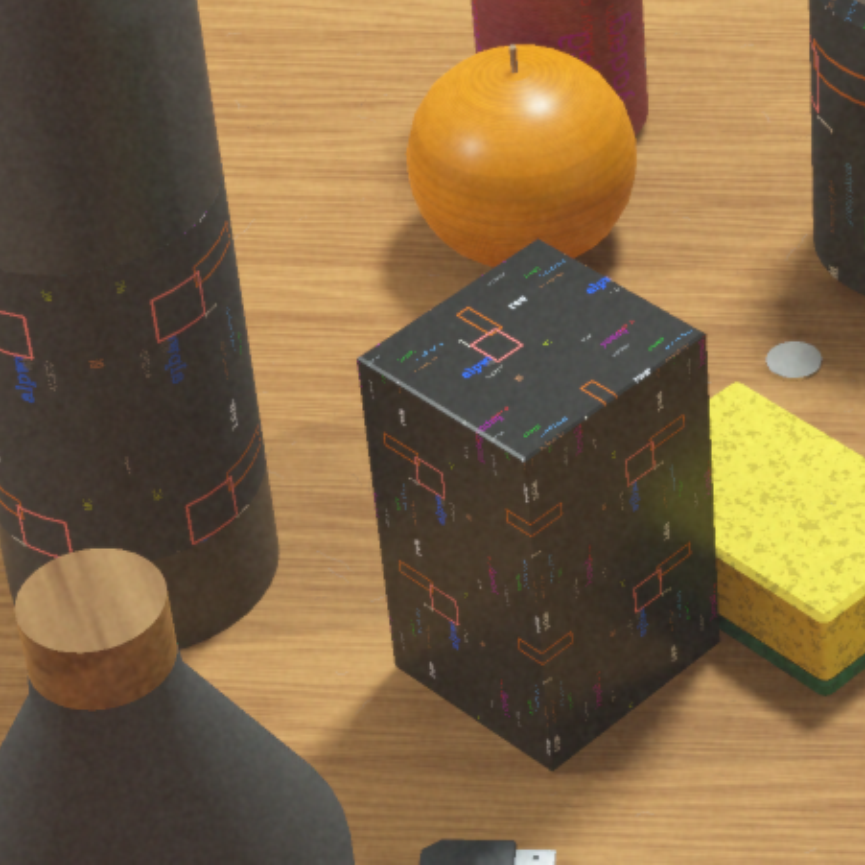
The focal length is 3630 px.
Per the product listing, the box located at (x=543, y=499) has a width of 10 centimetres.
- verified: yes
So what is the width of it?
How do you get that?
True size ≈ 10.0 cm (as stated)
There's nothing to calculate: the width is 10.0 cm.
